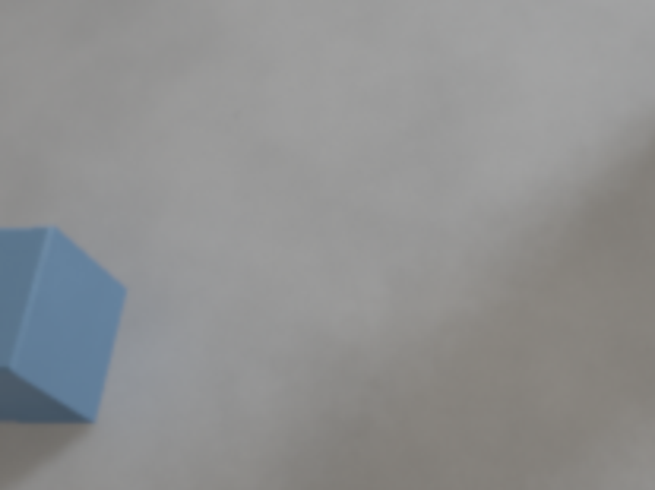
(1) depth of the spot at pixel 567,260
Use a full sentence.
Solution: The depth of the spot at pixel 567,260 is 231 mm.
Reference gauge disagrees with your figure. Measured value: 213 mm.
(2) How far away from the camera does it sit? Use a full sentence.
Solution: The distance between the lens and the spot at pixel 567,260 is 213 mm.
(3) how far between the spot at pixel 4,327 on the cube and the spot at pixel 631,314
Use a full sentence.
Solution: The spot at pixel 4,327 on the cube and the spot at pixel 631,314 are 116 mm apart.
